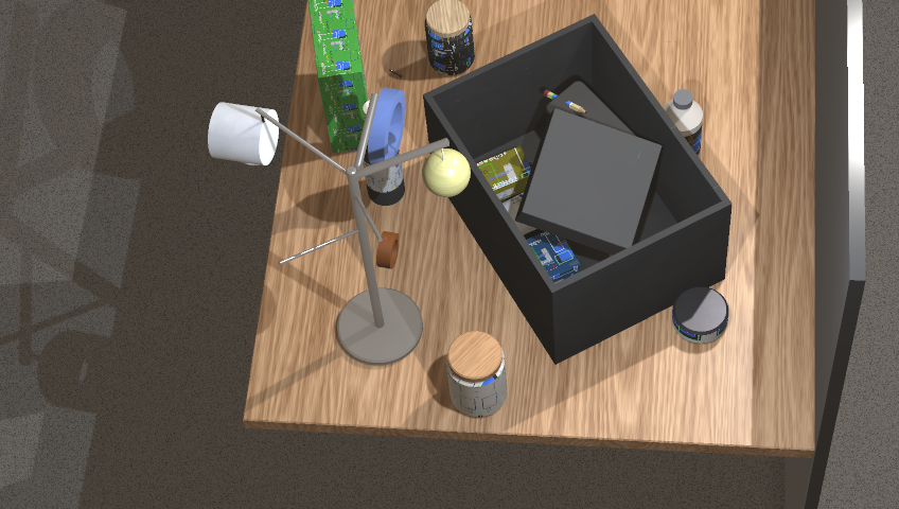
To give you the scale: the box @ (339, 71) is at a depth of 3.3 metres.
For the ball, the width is 0.07 metres.
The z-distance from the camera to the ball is 2.91 metres.
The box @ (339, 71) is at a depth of 3.3 metres.
